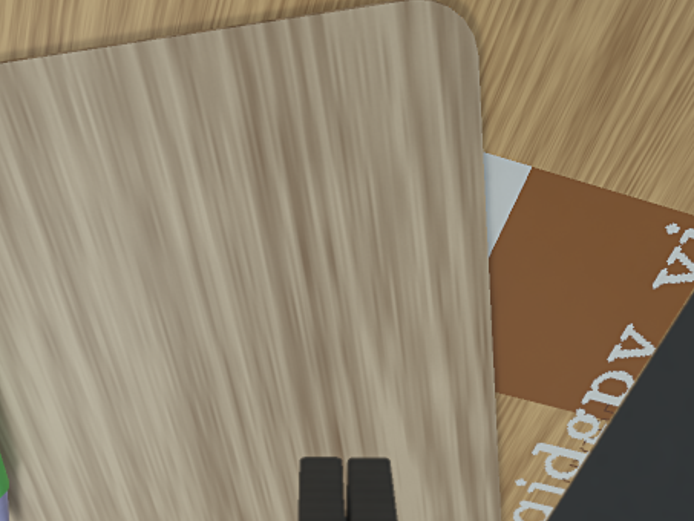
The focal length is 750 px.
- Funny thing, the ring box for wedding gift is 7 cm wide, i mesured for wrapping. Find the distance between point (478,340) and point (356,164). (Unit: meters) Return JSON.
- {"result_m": 0.061}
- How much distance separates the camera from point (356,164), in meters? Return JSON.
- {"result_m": 0.177}
